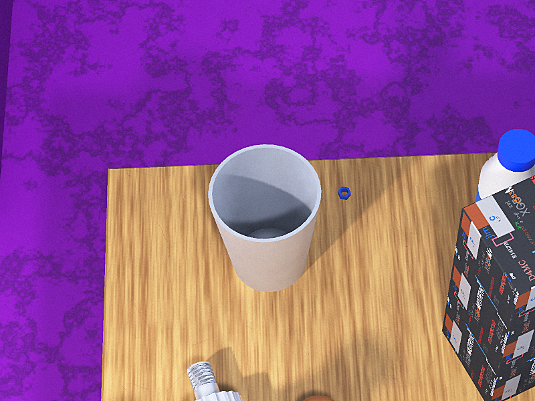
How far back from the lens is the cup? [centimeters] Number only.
122
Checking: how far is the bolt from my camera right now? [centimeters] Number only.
114
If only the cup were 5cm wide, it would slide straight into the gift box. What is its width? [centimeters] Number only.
8
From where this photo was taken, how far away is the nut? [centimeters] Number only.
126
